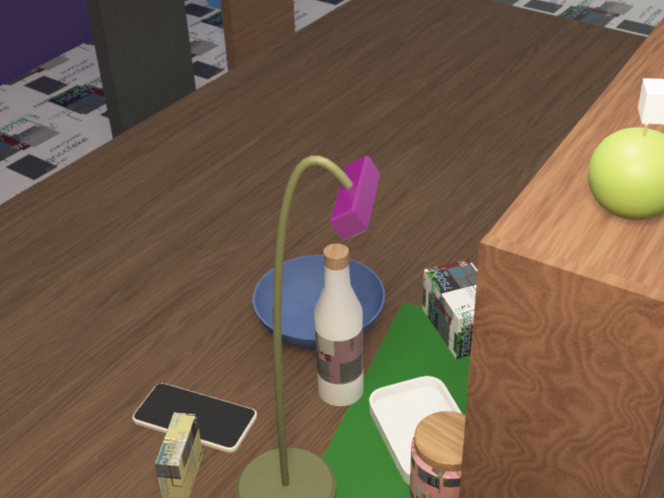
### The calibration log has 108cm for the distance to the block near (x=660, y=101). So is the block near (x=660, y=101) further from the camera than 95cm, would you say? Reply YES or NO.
YES

